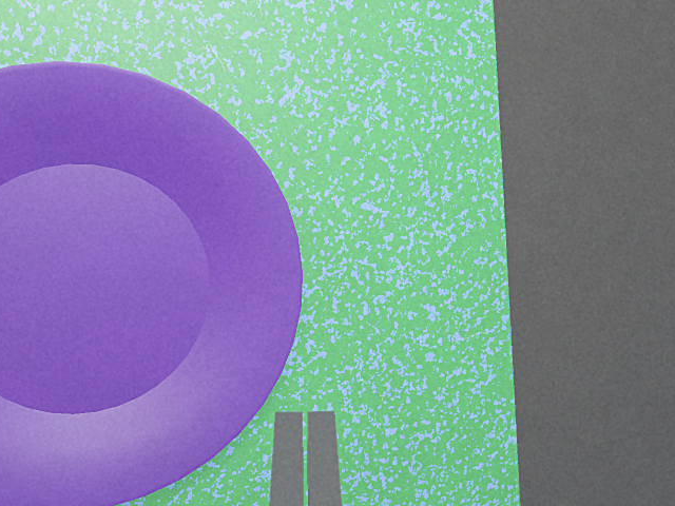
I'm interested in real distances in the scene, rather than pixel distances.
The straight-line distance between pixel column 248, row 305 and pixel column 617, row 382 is 125.1 centimeters.
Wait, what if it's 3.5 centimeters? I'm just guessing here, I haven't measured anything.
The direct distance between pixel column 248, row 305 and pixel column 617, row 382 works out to 125.1 centimeters.
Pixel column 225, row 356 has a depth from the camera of 43.5 centimeters.
